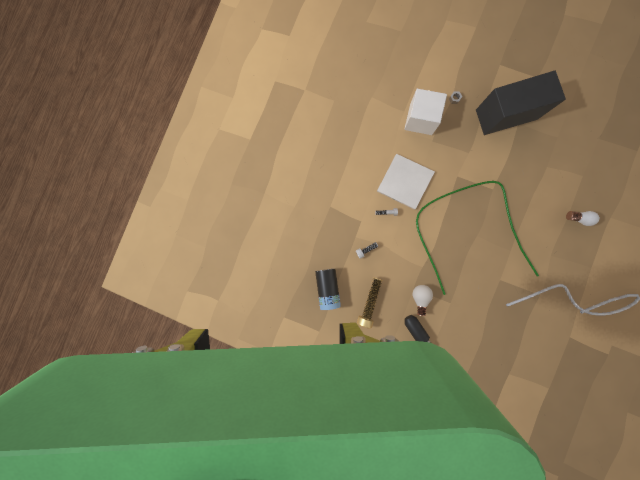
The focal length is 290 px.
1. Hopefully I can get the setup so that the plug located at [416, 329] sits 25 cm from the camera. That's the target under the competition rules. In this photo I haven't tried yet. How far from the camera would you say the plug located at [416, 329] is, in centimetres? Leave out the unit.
44.3
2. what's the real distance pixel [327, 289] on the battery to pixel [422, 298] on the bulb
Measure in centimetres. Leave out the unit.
14.4
